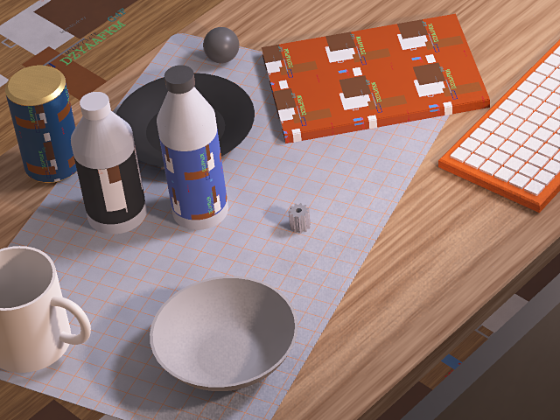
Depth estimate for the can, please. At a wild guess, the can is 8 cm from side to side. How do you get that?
Physical size ≈ 6.4 cm
Edge pixels: (15, 130), (73, 117)
Size in pixels = sqrt((73 - 15)^2 + (130 - 117)^2) = 59 px
Focal length ≈ 1780 px
Distance = focal length * physical size / size in pixels = 1780 * 6.4 / 59 = 193.1 cm
